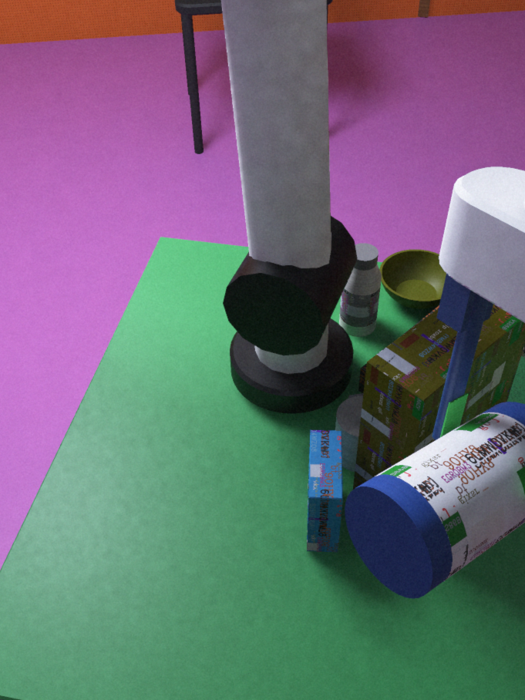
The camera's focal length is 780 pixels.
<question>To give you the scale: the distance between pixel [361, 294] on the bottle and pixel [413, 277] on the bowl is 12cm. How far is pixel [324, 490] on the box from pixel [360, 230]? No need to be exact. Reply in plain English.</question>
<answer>It comes to 142cm.</answer>
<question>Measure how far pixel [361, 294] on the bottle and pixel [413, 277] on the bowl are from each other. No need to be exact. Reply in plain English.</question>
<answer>It comes to 12cm.</answer>
